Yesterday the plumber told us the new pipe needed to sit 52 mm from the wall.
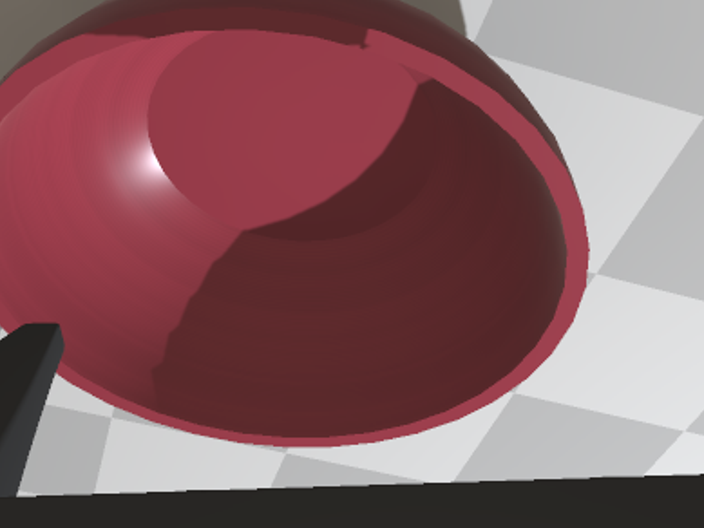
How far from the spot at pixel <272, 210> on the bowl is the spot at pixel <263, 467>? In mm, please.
89 mm.
